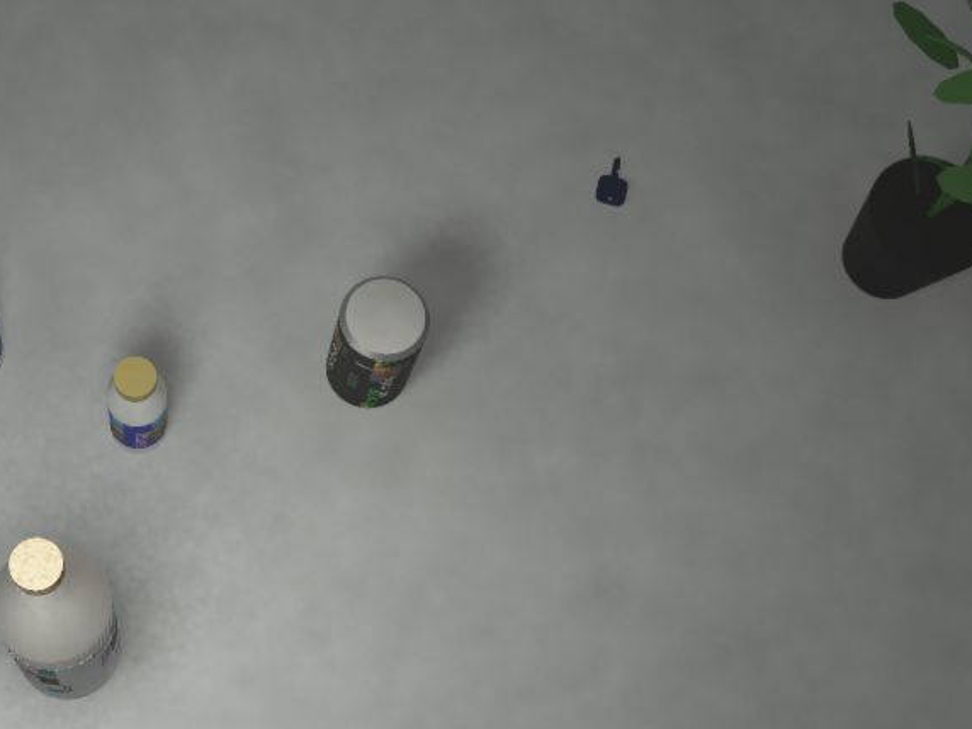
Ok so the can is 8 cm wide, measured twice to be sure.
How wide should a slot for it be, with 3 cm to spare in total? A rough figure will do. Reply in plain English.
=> Going by the figure you gave, it's 11 cm.
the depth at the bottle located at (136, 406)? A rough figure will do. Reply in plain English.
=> The depth is 148 cm.
